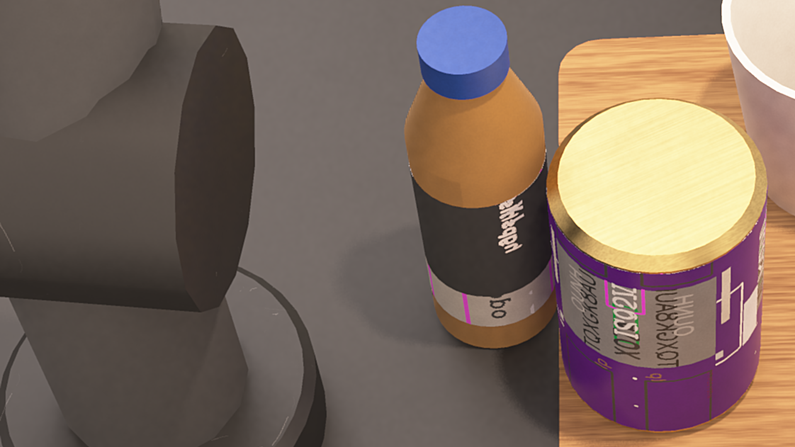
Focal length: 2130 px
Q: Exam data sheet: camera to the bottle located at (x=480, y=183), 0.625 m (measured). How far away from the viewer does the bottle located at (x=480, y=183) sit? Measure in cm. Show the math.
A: Distance from the camera = 62.5 cm (from the question)
No estimate is needed, so the answer is 62.5 cm.
